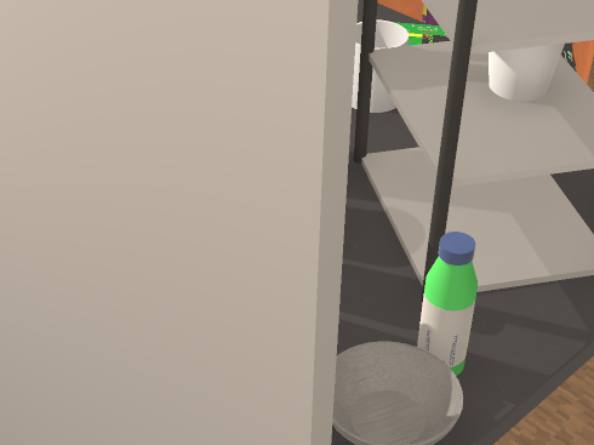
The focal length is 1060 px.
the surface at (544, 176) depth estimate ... 122 centimetres
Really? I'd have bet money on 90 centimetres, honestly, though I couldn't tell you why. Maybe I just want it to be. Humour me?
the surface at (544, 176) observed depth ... 122 centimetres
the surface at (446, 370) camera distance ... 94 centimetres
